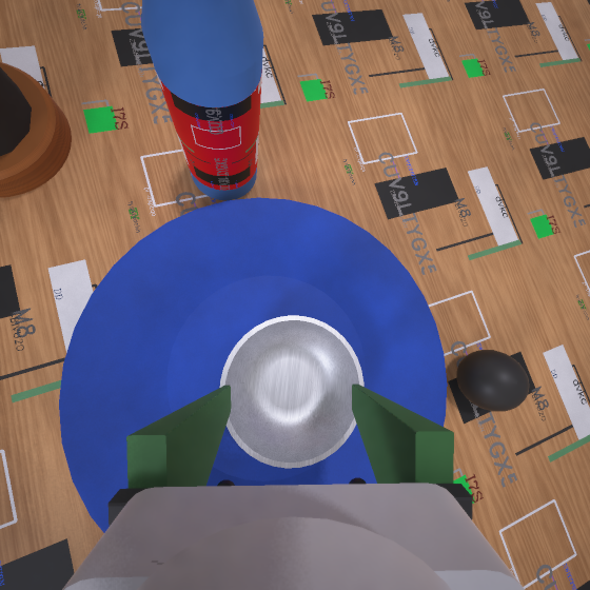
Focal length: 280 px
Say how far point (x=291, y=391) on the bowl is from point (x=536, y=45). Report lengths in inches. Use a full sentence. Measured in 3D, the distance from point (x=291, y=391) on the bowl to point (x=536, y=45) is 17.3 inches.
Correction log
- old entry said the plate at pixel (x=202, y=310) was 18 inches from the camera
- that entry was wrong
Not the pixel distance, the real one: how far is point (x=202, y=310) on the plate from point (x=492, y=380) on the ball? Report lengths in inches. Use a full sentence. A straight line from point (x=202, y=310) on the plate to point (x=492, y=380) on the ball would be 7.9 inches long.
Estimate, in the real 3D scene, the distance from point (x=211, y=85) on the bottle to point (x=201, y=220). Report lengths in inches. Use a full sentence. Measured point to point, point (x=211, y=85) on the bottle and point (x=201, y=220) are 3.3 inches apart.
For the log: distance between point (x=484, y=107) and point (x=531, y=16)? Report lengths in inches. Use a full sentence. Going straight from point (x=484, y=107) to point (x=531, y=16) covers 5.8 inches.
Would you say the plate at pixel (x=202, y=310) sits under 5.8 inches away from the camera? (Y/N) N
